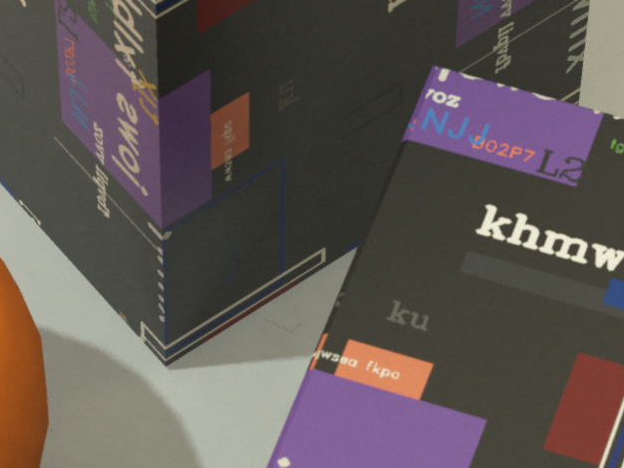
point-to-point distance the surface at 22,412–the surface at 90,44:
4.6 centimeters
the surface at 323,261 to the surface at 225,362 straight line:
2 centimeters
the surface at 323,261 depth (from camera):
54.9 centimeters
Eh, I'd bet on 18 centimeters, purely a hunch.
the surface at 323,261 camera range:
54.9 centimeters
